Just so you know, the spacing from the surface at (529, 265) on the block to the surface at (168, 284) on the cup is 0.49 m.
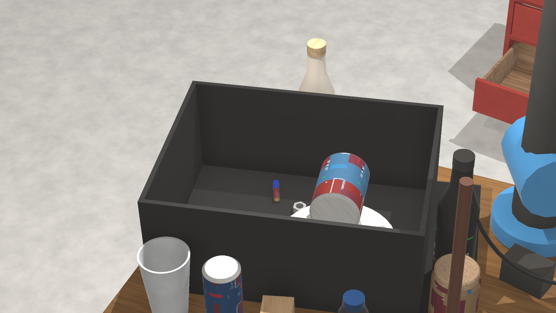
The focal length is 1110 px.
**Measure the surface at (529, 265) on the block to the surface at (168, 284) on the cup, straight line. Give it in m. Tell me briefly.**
According to the information above, 0.49 m.

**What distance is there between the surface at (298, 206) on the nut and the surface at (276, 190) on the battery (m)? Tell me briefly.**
0.04 m

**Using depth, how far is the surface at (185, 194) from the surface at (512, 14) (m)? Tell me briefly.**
Straight line: 1.47 m.

